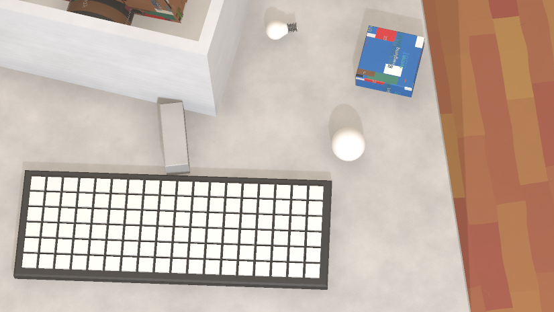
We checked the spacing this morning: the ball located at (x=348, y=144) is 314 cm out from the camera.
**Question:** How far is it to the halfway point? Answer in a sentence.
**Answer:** That would be 157 cm.

